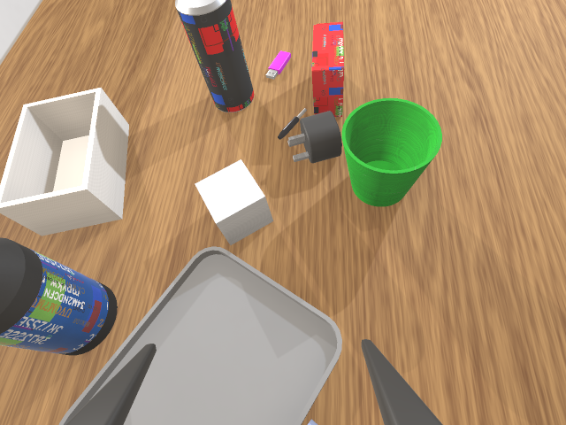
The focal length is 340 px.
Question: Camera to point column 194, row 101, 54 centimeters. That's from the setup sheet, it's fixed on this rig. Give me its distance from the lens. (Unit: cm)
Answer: 54 centimeters

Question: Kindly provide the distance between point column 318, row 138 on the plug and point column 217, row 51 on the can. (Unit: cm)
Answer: approximately 16.6 centimeters

